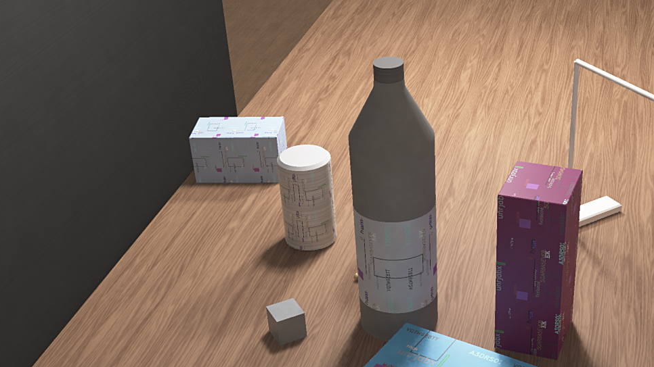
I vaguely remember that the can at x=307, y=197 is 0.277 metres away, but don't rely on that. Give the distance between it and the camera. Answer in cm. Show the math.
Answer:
True span ≈ 6.4 cm
Endpoints: (281, 200), (333, 195)
Span in the image = √((333 − 281)² + (200 − 195)²) = 52 px
Focal length ≈ 1000 px
Depth = focal length × true span / span in the image = 1000 × 6.4 / 52 = 123.1 cm
